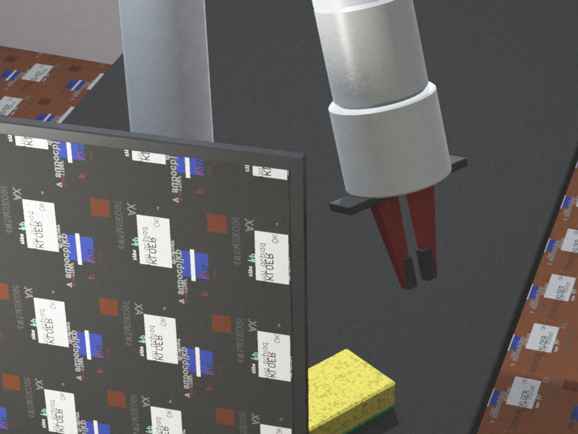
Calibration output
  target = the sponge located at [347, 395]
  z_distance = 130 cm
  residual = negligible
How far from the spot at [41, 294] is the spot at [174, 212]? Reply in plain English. 10.5 cm
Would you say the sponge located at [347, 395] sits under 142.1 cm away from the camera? yes
